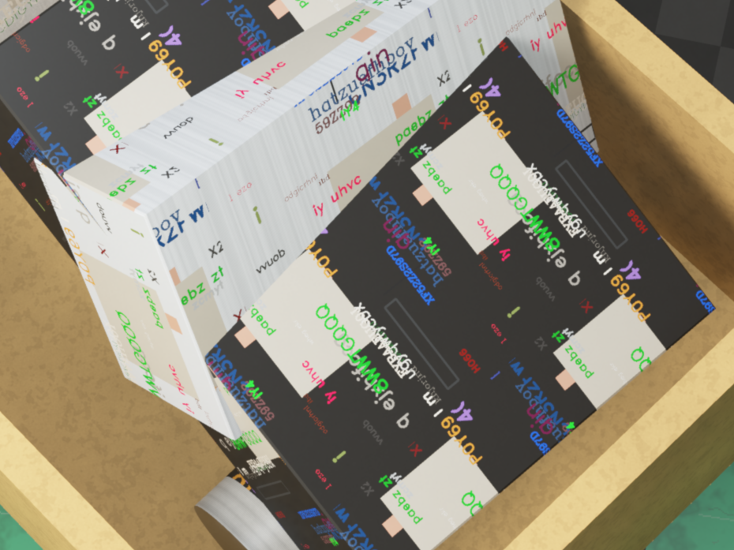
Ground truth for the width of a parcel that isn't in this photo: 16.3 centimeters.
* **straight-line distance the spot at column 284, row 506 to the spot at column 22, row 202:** 20.6 centimeters
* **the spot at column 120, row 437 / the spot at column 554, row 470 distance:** 16 centimeters
